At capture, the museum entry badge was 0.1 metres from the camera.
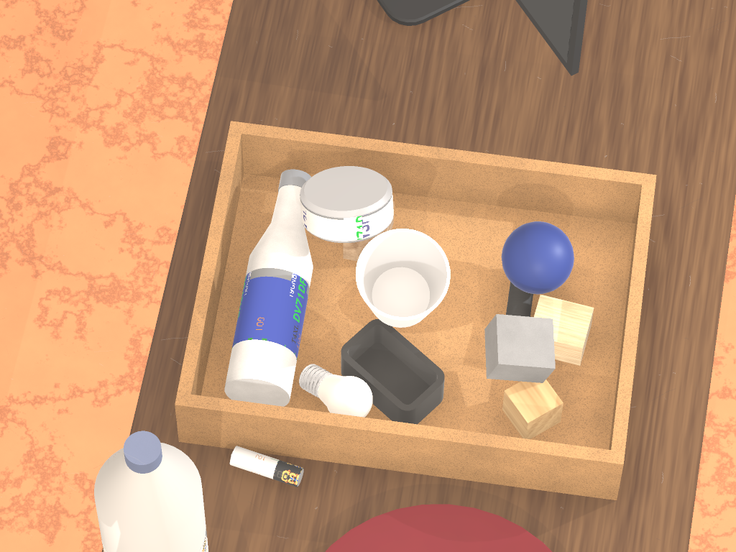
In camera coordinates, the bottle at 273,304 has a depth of 2.71 metres.
